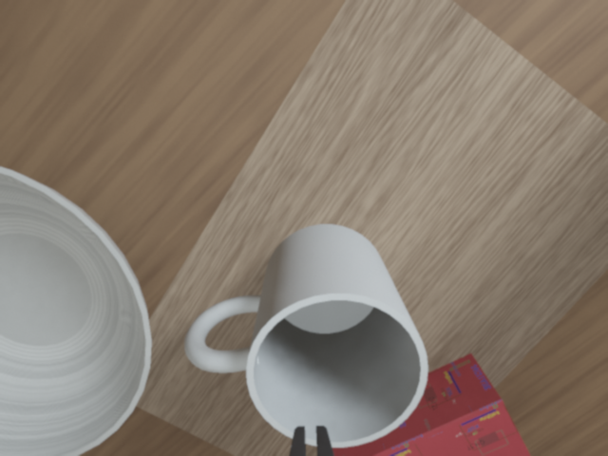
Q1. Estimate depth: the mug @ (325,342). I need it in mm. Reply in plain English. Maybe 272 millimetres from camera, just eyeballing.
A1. Roughly 261 millimetres from the viewpoint.

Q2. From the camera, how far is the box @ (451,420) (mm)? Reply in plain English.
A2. Maybe 242 millimetres.

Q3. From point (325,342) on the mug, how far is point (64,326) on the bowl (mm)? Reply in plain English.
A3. 169 millimetres or so.

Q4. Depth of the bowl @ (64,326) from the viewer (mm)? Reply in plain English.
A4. Its depth is about 269 millimetres.

